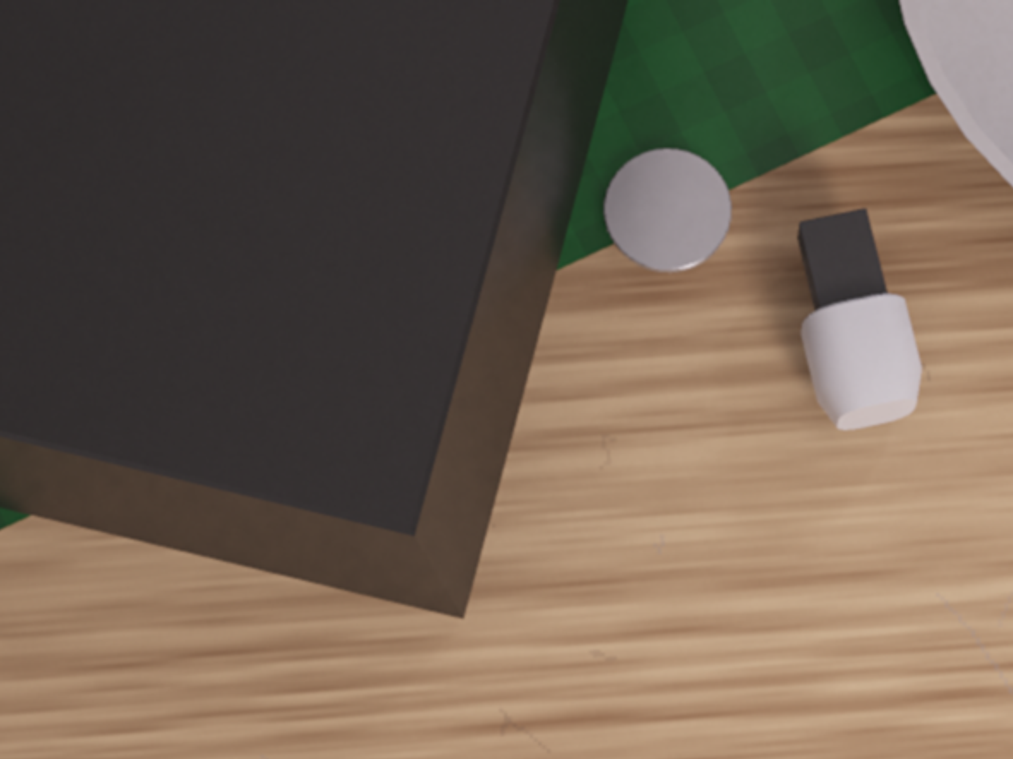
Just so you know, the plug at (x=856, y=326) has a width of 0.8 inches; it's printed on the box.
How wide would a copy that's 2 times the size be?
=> 1.6 inches
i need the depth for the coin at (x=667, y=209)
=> about 16.1 inches
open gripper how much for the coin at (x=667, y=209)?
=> about 1 inch
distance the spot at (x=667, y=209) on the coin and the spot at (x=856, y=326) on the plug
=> about 1.9 inches
